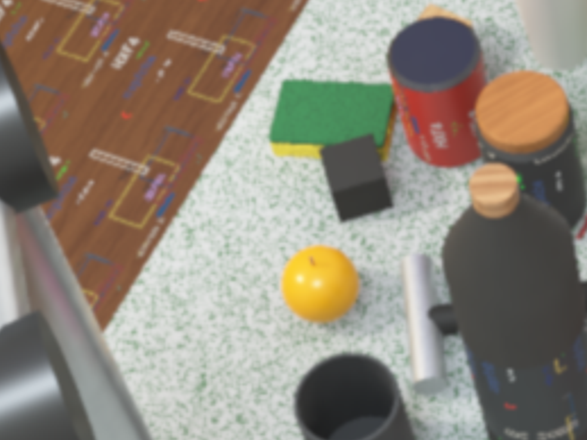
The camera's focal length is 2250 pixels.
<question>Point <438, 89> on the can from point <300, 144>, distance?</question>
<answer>Approx. 15 cm</answer>
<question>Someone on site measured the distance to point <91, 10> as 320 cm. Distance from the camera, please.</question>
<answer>320 cm</answer>
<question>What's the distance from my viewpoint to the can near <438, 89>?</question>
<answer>Approx. 169 cm</answer>
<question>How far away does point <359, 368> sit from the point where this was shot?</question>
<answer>Approx. 161 cm</answer>
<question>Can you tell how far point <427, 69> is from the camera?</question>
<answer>Approx. 170 cm</answer>
